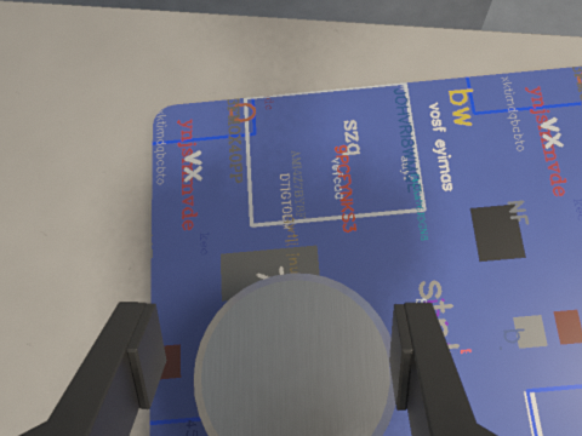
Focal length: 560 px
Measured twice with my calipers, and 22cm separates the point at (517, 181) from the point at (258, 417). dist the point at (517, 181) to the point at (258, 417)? 22cm
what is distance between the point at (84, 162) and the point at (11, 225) about 6.3cm
